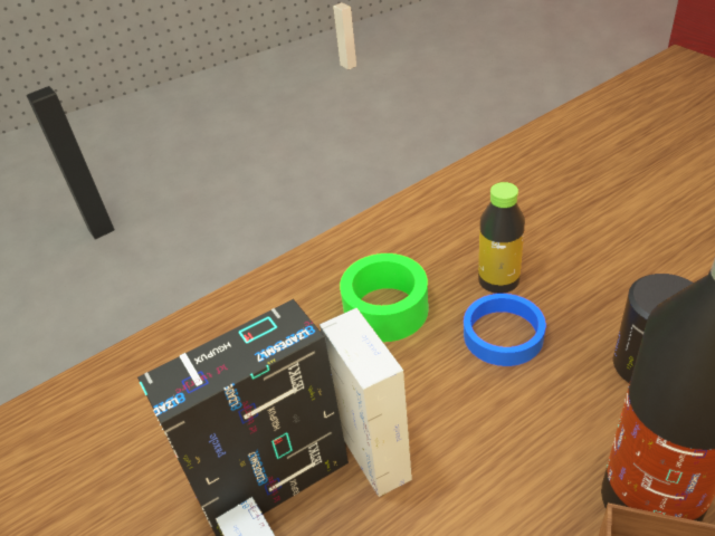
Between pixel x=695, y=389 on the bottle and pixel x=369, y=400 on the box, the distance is 0.244 metres.
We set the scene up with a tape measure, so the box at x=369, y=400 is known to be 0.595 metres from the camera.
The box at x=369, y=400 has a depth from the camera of 0.595 metres.
